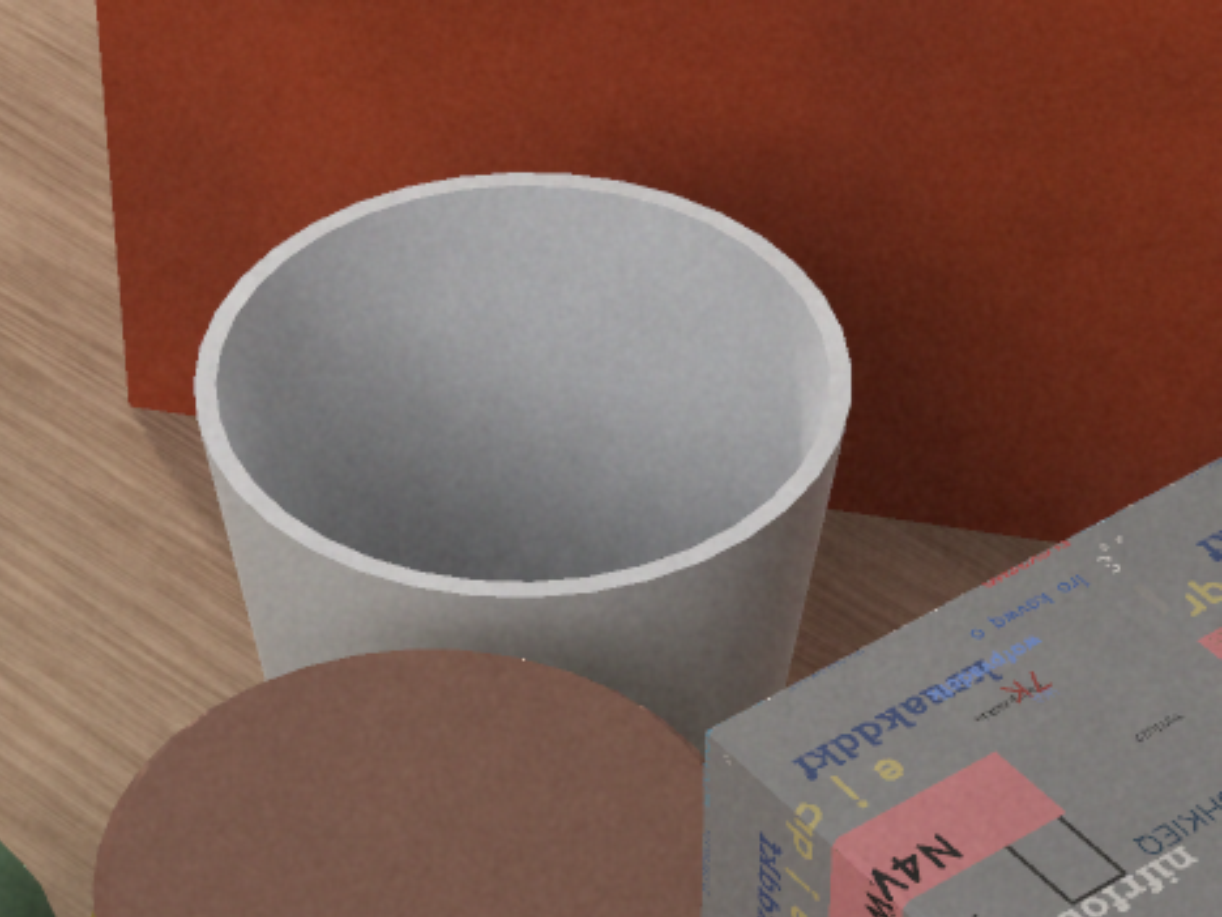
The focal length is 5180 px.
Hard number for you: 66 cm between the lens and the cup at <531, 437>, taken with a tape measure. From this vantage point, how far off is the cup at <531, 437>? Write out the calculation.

Depth = 66.0 cm (from the question)
There's nothing to calculate: the depth is 66.0 cm.
